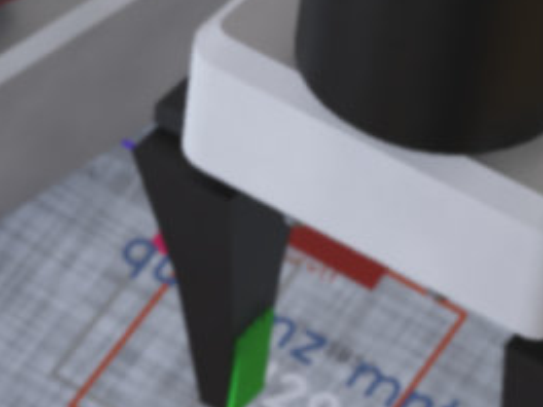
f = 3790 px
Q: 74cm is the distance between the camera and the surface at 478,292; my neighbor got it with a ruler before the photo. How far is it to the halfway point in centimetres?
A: That comes to 37cm.
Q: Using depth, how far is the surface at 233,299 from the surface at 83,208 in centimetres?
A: It comes to 46cm.
